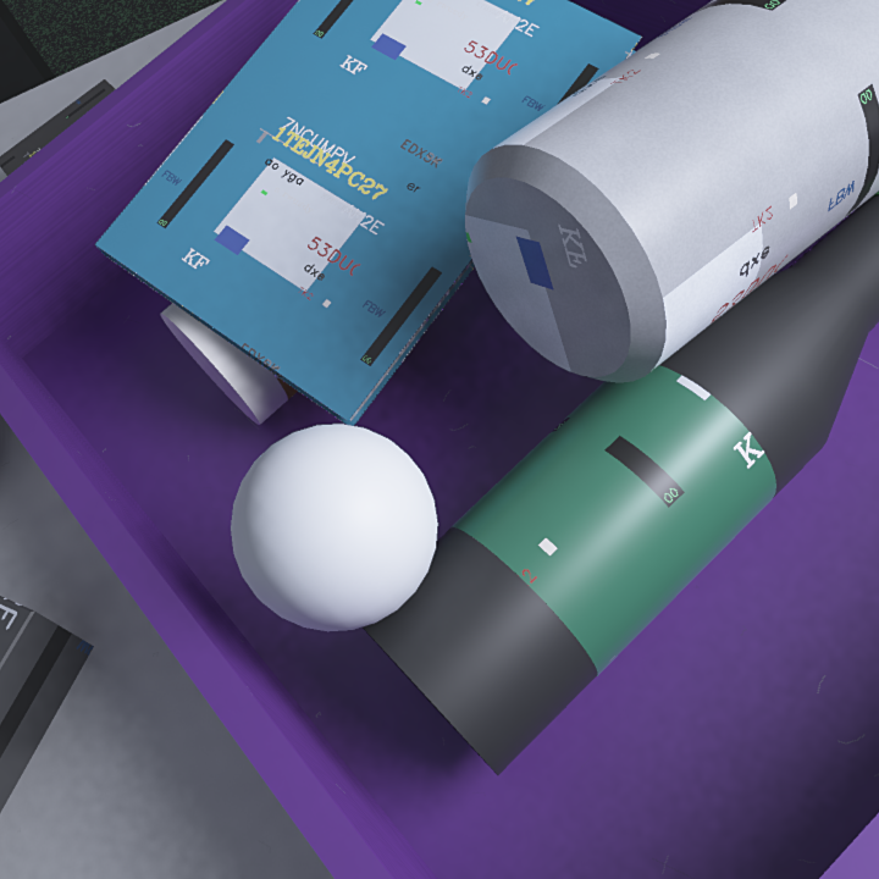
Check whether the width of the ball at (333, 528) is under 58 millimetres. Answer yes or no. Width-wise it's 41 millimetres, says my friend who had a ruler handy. yes
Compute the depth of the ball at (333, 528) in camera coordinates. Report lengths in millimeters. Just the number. 168
